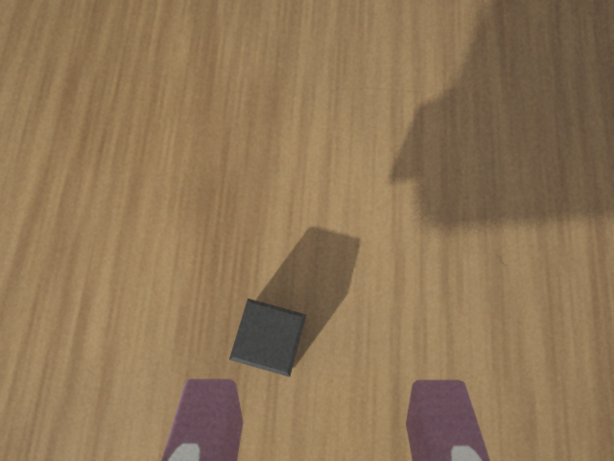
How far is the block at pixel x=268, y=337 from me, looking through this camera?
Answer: 5.1 in
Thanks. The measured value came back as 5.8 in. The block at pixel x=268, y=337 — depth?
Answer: 5.8 in
